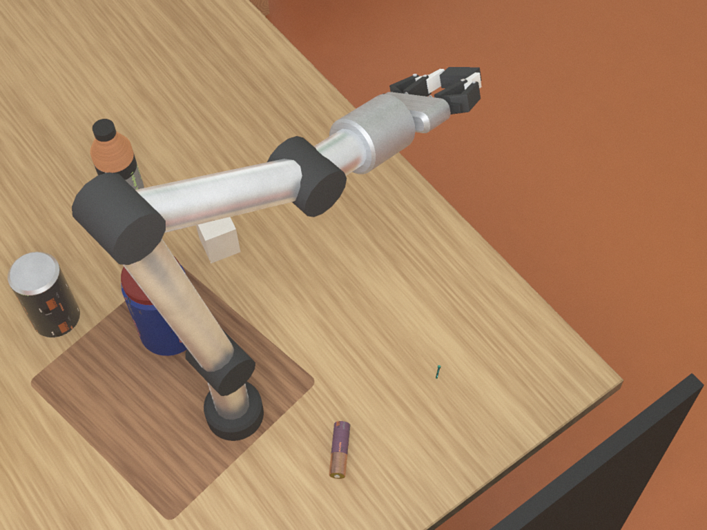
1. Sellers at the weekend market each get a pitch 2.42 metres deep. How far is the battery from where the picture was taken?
roughly 1.36 metres
